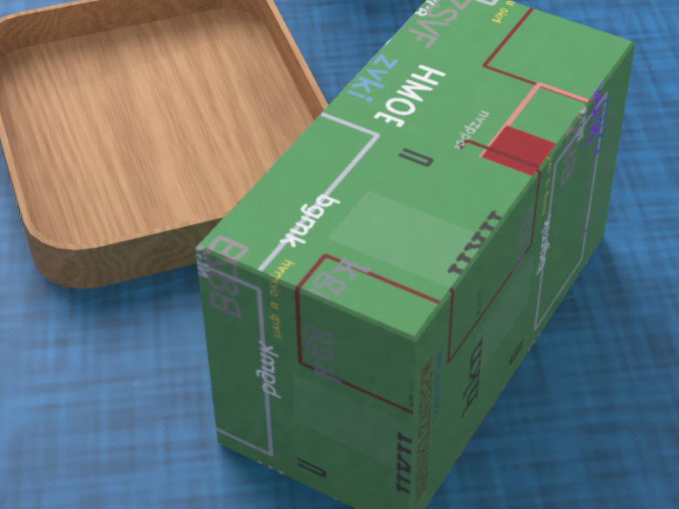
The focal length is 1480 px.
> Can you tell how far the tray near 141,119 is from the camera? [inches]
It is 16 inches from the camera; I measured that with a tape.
That's 16 inches.
